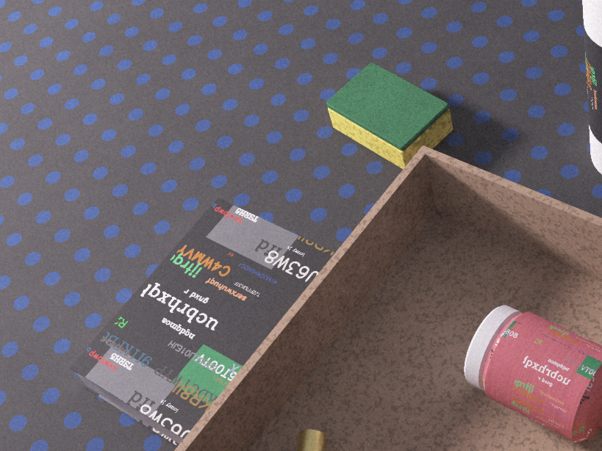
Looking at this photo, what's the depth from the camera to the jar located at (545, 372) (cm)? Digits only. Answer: 81.4
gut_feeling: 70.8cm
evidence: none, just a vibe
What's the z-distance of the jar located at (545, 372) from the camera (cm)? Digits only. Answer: 81.4
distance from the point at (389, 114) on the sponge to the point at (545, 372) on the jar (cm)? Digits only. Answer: 30.8
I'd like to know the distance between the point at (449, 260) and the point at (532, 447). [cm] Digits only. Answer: 17.8
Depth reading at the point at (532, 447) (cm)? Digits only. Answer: 85.3
